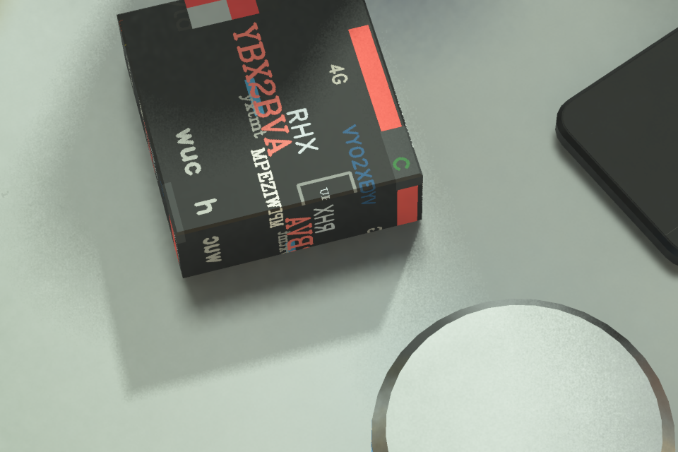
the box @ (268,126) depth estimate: 26.5 inches
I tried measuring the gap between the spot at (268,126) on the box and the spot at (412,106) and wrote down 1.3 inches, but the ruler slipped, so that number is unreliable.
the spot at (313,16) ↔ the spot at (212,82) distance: 1.6 inches
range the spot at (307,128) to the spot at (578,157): 3.4 inches
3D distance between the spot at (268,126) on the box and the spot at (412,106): 2.3 inches
